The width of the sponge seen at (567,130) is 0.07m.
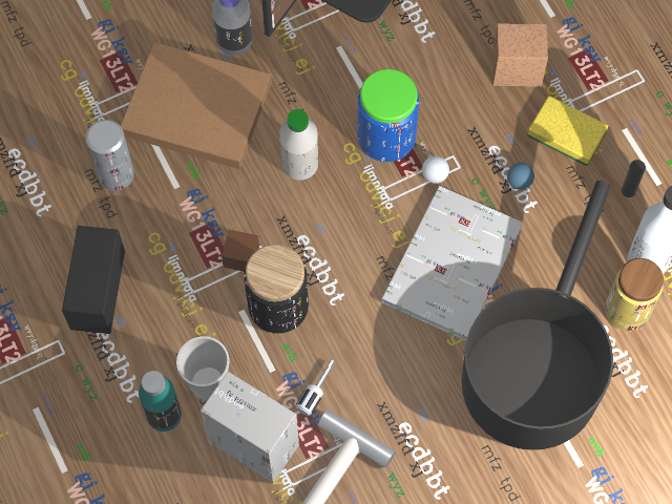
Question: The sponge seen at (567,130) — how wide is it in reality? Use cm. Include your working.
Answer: Actual size = 7.0 cm (your figure)
No estimate is needed, so the answer is 7.0 cm.
